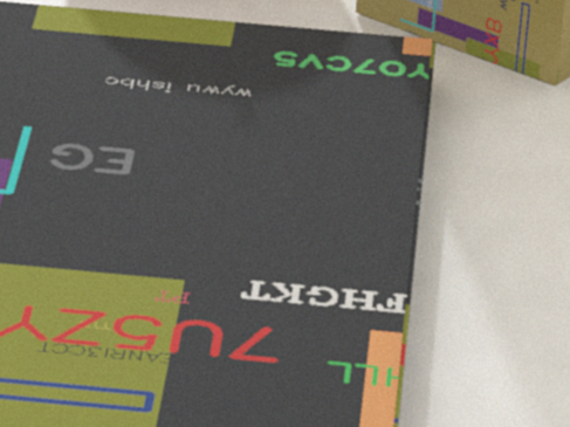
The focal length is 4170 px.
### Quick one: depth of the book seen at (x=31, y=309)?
~923mm.

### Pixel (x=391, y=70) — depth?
~1038mm.

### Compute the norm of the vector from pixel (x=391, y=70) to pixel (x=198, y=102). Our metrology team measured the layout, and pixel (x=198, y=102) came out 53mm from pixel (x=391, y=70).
53mm.

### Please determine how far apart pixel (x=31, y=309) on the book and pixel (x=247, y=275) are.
~52mm.

